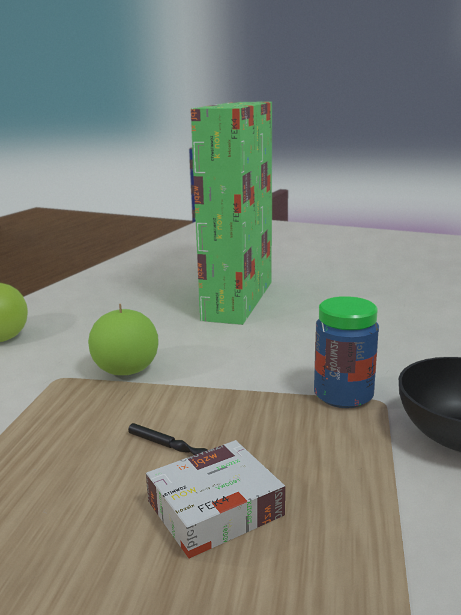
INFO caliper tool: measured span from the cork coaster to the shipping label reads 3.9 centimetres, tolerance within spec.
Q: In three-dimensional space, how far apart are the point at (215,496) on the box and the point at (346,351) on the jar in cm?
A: 20.3
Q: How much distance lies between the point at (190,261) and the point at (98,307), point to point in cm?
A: 25.8
